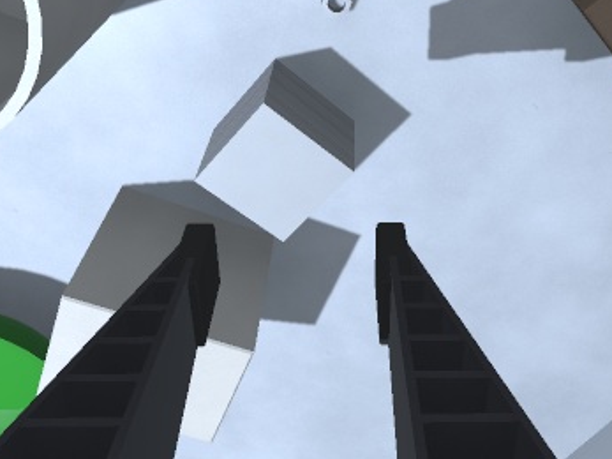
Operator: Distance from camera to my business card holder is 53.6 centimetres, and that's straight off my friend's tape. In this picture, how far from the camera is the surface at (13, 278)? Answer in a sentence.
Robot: Its depth is about 32.8 centimetres.
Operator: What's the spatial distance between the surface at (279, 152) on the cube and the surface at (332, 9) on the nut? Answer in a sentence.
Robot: The distance is about 5.6 centimetres.
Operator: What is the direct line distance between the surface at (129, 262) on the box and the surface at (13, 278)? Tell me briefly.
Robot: Roughly 9.5 centimetres in a straight line.
